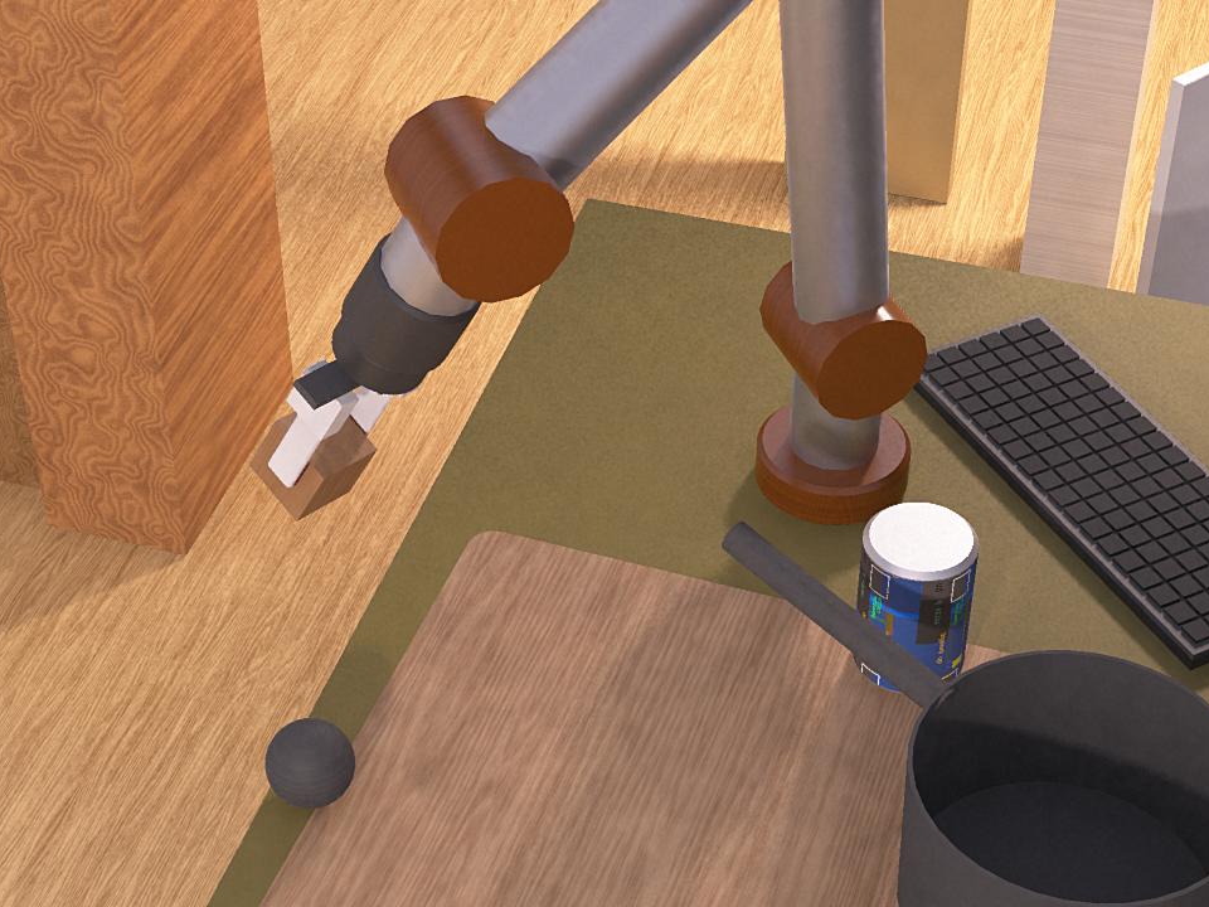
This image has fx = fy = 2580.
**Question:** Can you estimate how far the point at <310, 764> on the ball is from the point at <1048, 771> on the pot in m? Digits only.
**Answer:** 0.46

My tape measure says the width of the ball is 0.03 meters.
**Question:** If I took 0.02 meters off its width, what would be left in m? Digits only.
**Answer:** 0.01

